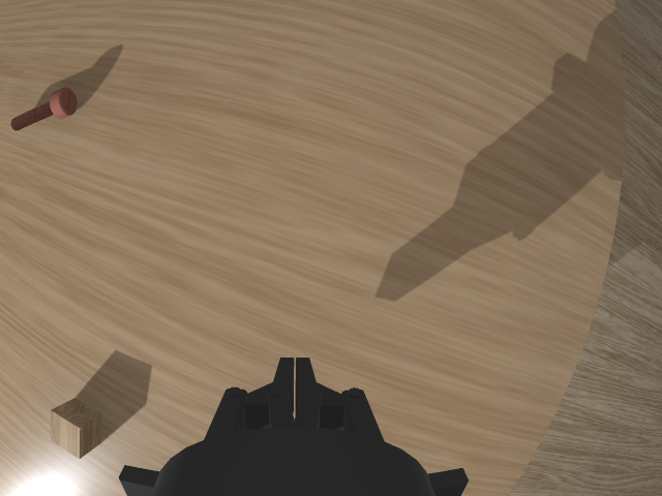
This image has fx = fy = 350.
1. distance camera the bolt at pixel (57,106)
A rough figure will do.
0.15 m from the camera.
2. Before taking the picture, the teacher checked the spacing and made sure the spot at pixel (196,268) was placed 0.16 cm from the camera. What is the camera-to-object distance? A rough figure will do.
About 0.16 m, going by the photo. Is 0.16 cm a typo?
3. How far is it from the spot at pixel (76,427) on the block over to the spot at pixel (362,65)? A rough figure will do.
0.25 m or so.
